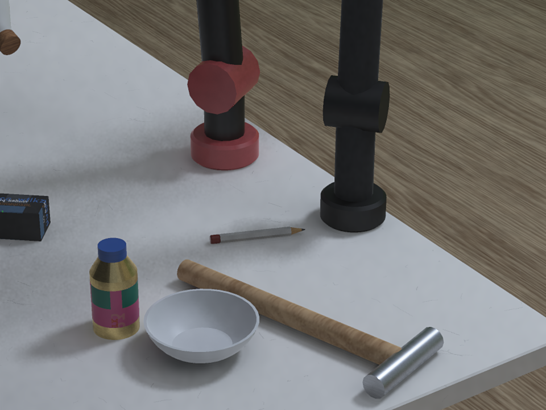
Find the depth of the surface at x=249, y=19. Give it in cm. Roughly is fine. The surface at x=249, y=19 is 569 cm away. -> 569 cm.
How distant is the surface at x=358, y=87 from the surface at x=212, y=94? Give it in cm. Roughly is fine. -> Around 33 cm.
